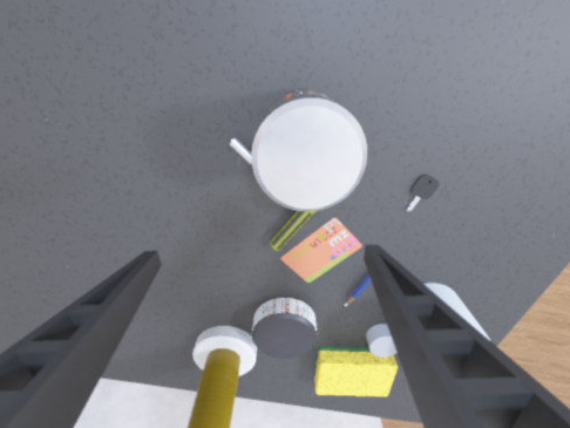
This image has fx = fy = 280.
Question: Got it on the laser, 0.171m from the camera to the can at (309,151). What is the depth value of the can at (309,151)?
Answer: I'll go with the given 0.171m.

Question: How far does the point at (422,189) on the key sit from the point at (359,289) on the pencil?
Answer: It comes to 0.145m.

